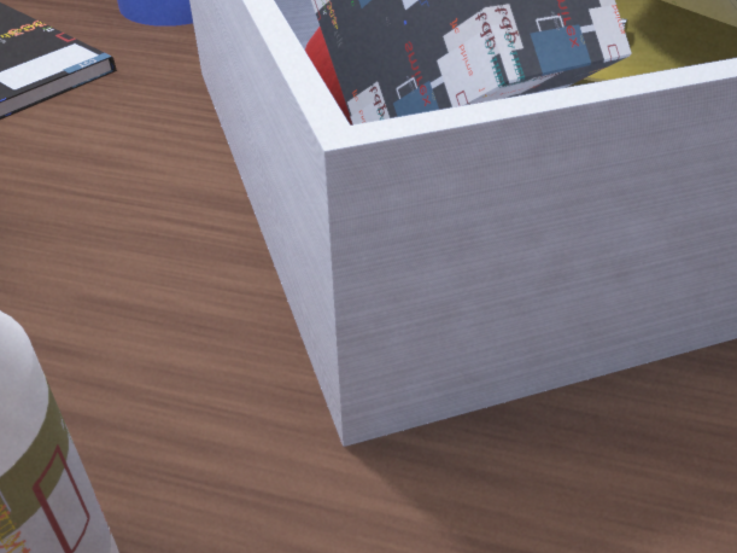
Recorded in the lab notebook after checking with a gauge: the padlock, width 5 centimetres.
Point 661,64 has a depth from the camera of 46.2 centimetres.
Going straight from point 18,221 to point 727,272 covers 31.3 centimetres.
